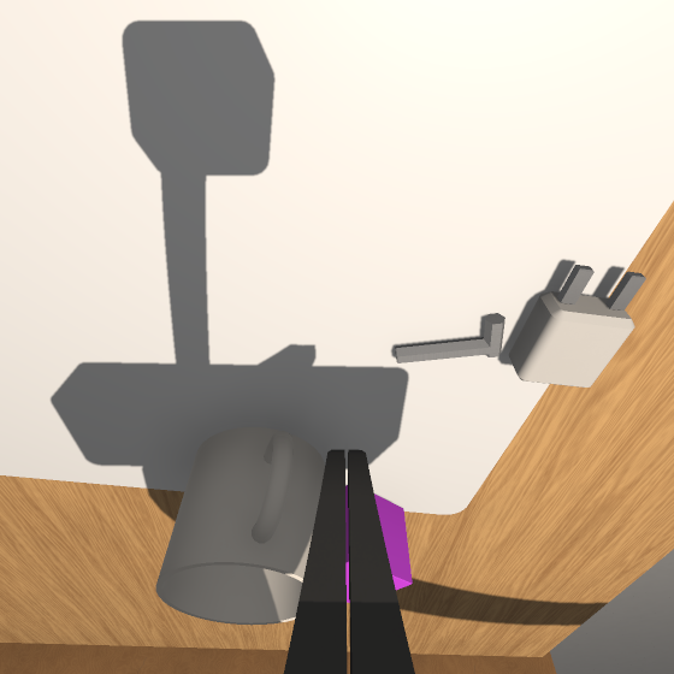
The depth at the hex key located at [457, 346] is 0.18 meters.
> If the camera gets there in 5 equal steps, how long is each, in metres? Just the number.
0.036
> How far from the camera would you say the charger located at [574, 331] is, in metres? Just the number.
0.158
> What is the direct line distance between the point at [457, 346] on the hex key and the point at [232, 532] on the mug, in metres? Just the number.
0.122
